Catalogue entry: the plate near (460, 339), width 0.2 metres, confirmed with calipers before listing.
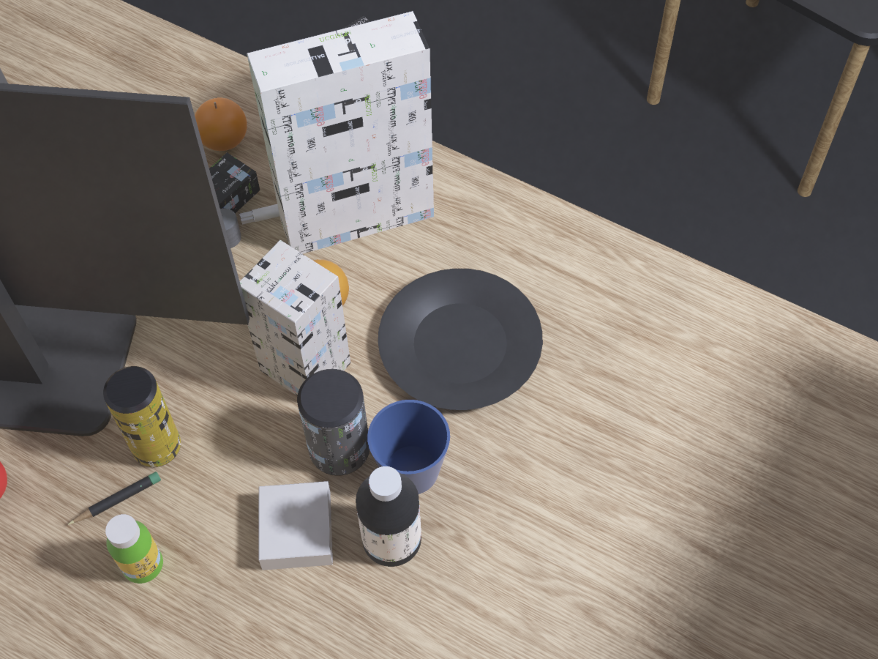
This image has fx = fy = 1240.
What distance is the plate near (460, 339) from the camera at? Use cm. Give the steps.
Real size ~ 20.0 cm (your figure)
Edge pixels: (378, 339), (542, 339)
Size in pixels = 542 - 378 = 164 px
Distance = focal length * real size / size in pixels = 1240 * 20.0 / 164 = 151.2 cm
